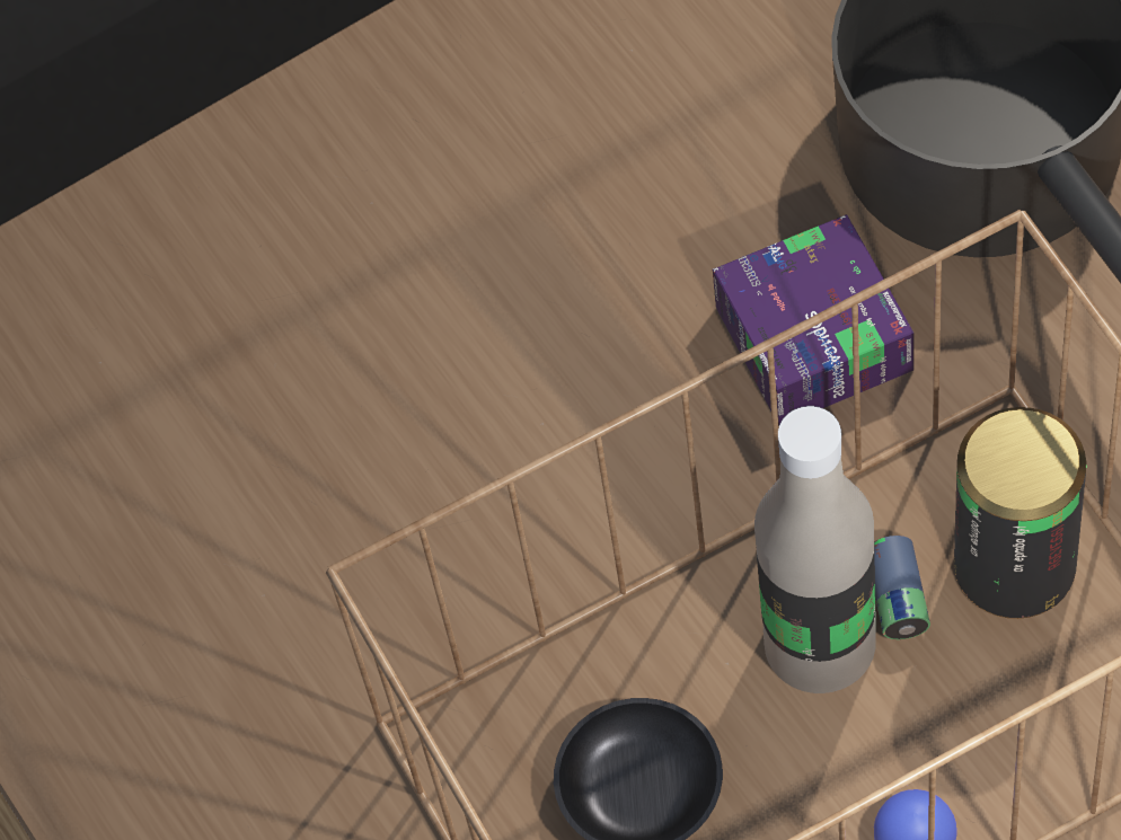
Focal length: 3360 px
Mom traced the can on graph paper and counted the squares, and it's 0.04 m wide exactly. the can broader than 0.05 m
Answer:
no
